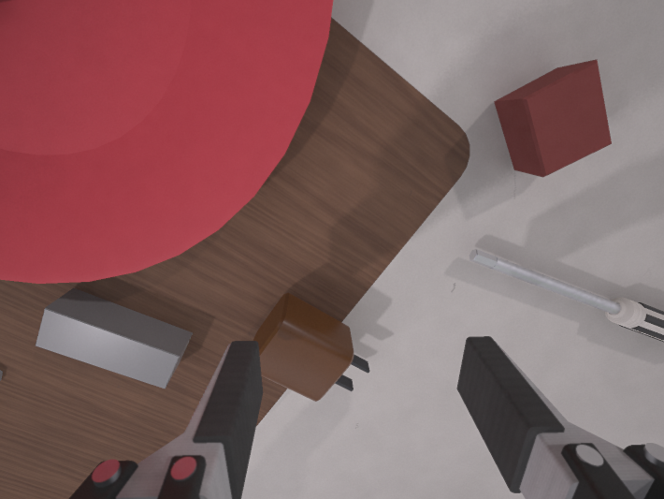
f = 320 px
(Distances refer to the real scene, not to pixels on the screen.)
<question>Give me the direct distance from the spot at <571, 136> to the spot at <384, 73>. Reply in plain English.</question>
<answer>A string stretched from the spot at <571, 136> to the spot at <384, 73> would measure 2.6 inches.</answer>
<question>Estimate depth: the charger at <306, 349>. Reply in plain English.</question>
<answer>The z-distance from the camera to the charger at <306, 349> is 5 inches.</answer>
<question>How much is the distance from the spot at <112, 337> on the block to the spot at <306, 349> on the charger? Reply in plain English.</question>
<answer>A string stretched from the spot at <112, 337> on the block to the spot at <306, 349> on the charger would measure 3.1 inches.</answer>
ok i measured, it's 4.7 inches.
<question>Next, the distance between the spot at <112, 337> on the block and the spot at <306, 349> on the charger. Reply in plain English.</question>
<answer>A straight line from the spot at <112, 337> on the block to the spot at <306, 349> on the charger would be 4.7 inches long.</answer>
